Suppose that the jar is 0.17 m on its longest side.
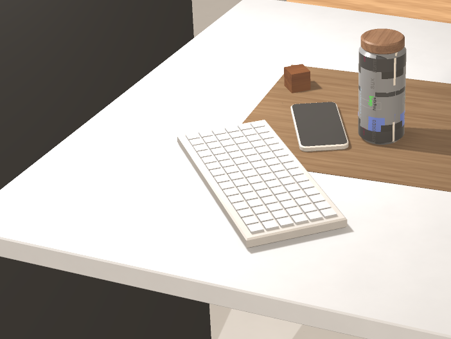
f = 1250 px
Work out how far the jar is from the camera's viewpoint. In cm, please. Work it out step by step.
Real size: about 17.0 cm (as stated)
Edges: (382, 28), (382, 144)
Size in pixels = 144 - 28 = 116 px
Distance = focal length * real size / size in pixels = 1250 * 17.0 / 116 = 183.2 cm
